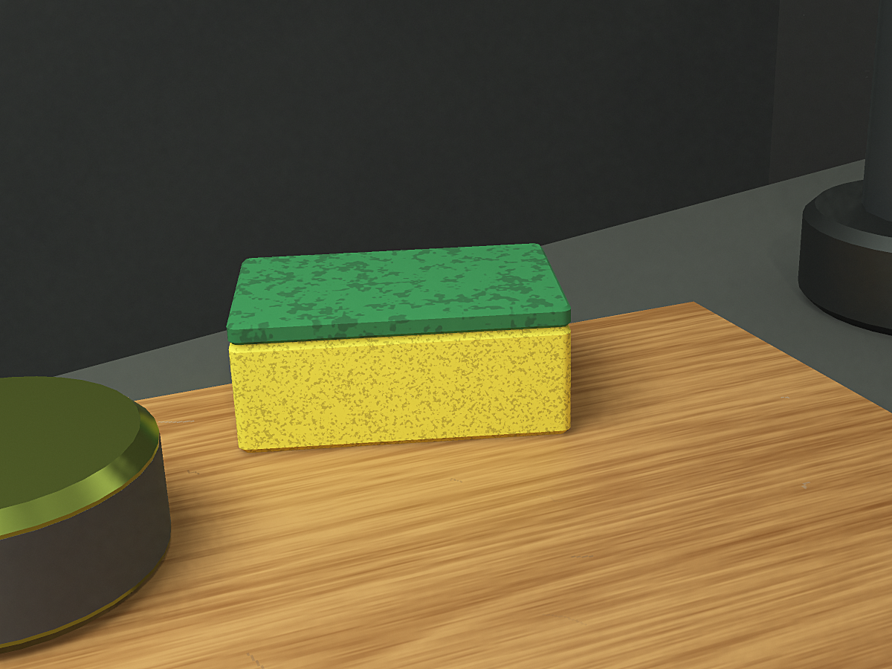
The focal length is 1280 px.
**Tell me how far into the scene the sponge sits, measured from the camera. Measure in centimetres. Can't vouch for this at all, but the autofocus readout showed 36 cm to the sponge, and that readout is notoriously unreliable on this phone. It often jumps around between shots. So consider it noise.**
Approximately 36.1 cm

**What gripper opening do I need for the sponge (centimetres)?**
Approximately 9.6 cm

